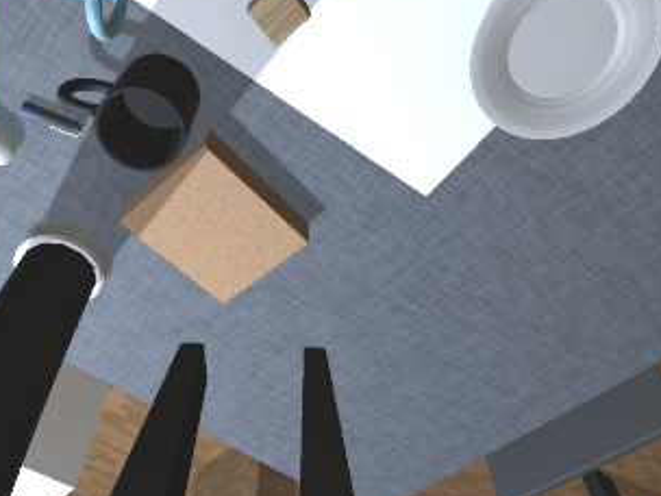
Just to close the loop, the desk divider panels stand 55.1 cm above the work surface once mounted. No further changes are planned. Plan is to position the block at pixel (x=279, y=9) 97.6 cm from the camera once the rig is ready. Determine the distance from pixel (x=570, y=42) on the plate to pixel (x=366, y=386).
43.9 cm.
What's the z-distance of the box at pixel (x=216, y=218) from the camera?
50.4 cm.
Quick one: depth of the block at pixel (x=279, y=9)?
40.6 cm.
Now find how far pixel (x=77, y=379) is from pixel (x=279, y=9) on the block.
135 cm.
